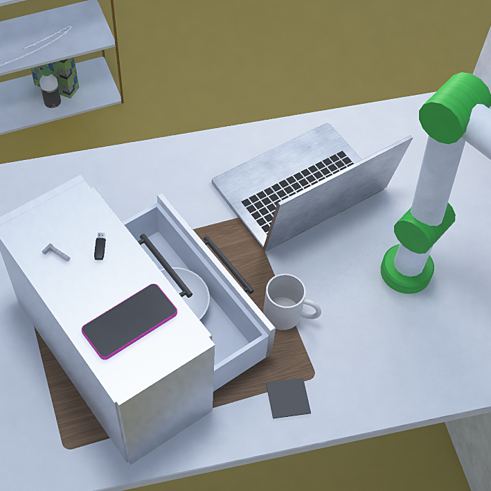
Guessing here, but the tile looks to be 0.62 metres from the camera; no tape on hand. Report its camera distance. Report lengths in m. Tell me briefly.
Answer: Depth: 1.61 metres.
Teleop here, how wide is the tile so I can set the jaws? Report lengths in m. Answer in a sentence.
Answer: That'd be about 0.07 metres.
